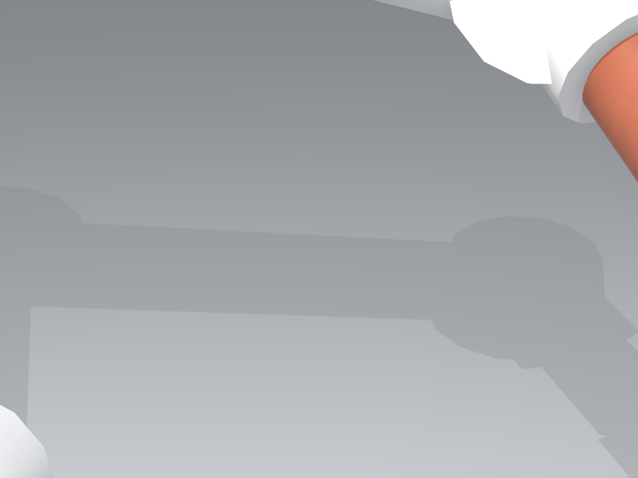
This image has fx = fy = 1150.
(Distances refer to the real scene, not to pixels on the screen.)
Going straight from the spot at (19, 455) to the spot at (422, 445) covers 15.3 inches.
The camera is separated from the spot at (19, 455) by 22.4 inches.
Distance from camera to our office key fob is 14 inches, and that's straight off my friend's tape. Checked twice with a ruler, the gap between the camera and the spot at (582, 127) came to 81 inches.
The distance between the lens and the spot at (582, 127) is 81 inches.
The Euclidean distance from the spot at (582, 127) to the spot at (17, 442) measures 64 inches.
